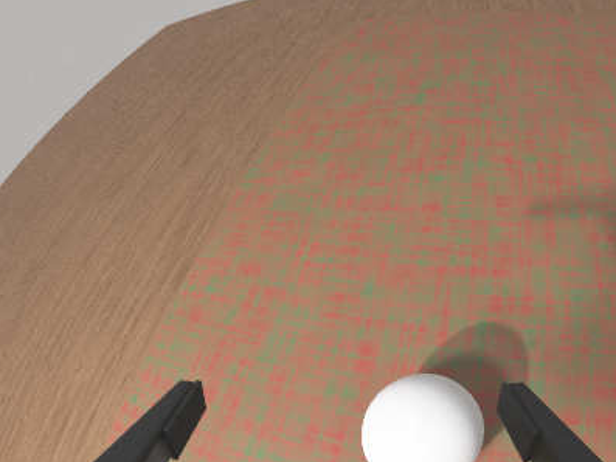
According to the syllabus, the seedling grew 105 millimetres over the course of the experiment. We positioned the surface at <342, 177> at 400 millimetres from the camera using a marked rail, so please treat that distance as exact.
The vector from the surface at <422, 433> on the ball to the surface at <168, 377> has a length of 227 millimetres.
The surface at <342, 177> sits 400 millimetres from the camera.
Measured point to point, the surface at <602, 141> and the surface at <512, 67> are 180 millimetres apart.
